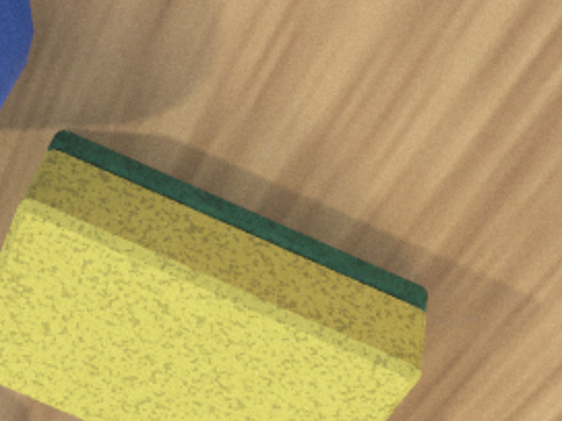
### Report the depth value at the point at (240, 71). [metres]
0.235

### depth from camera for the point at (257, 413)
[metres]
0.259

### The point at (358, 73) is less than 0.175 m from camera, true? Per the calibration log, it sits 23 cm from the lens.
Nope.

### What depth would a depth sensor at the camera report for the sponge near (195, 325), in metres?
0.243

